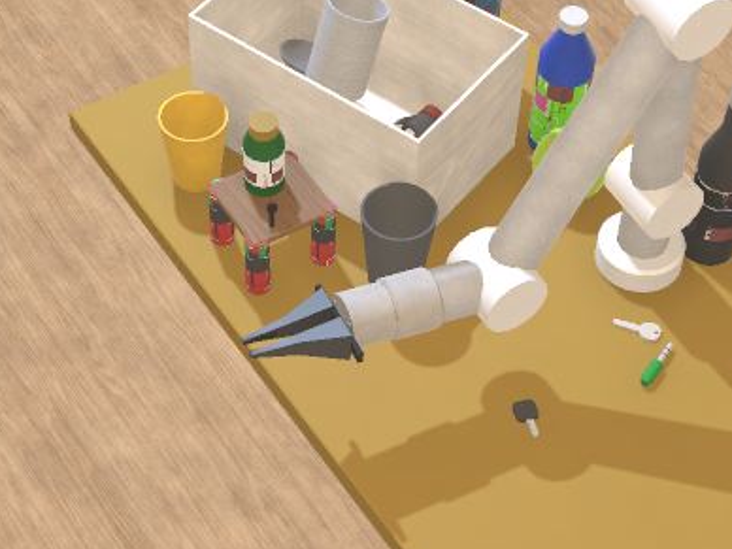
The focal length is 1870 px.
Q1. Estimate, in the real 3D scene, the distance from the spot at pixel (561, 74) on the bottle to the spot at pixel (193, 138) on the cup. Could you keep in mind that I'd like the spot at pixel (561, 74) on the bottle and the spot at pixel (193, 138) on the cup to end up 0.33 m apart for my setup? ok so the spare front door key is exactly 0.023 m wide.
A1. 0.41 m.

